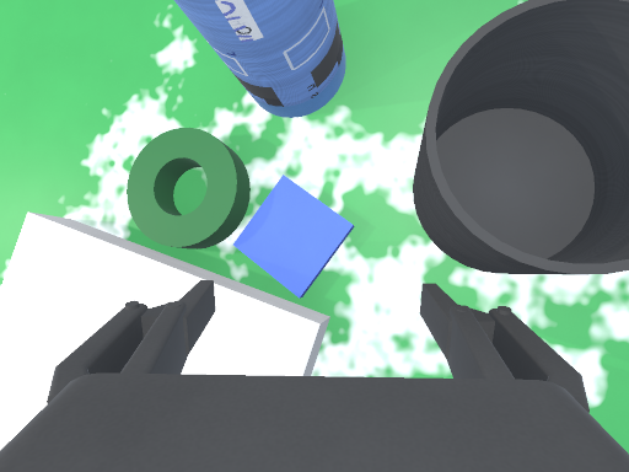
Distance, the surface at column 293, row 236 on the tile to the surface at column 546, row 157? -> 130 millimeters.
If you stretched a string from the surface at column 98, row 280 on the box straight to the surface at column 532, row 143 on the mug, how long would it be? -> 229 millimeters.
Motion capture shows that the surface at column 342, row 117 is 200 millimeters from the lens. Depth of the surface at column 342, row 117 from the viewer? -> 200 millimeters.
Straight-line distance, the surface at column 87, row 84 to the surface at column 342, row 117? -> 165 millimeters.
